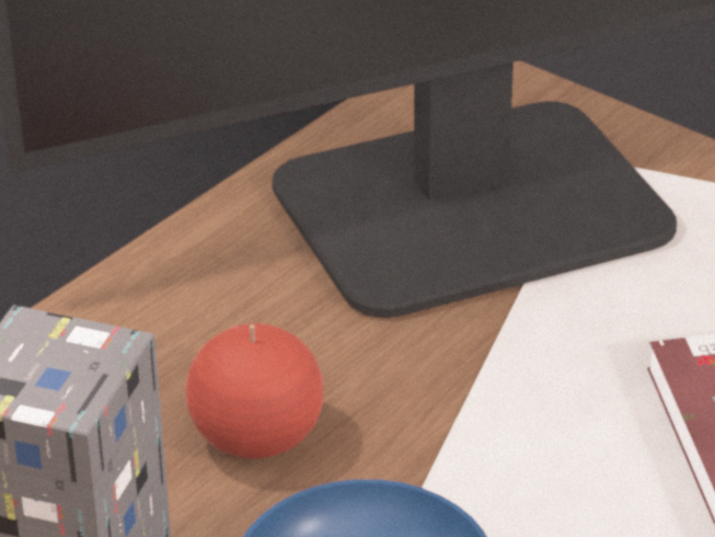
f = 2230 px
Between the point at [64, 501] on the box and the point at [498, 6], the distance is 18.9 inches.
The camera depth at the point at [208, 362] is 46.7 inches.
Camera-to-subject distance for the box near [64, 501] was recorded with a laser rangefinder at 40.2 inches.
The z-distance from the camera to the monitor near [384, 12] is 53.6 inches.
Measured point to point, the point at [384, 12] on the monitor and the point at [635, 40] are 75.4 inches apart.
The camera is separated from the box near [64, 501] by 40.2 inches.
